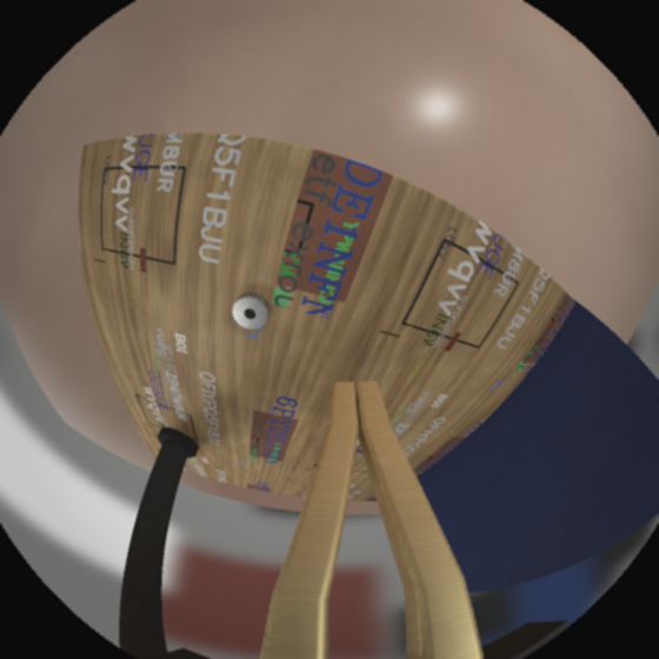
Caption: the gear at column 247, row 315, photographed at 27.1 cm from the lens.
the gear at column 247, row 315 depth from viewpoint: 27.1 cm
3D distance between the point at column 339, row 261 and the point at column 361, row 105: 119.4 cm
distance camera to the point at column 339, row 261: 24.6 cm
